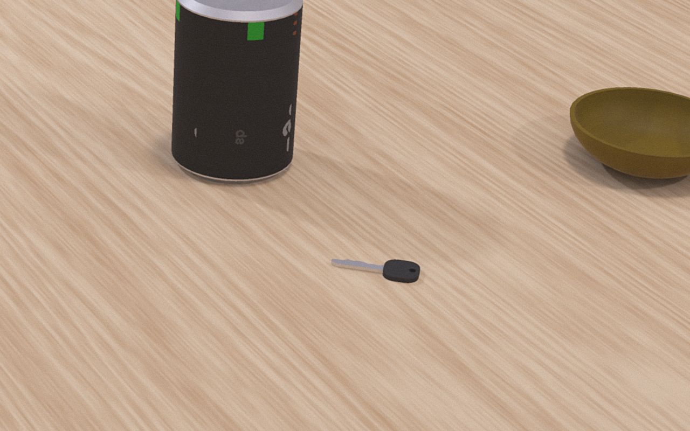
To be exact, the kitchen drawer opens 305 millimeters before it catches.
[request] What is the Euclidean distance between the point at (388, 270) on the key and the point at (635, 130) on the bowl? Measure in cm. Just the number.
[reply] 25.6
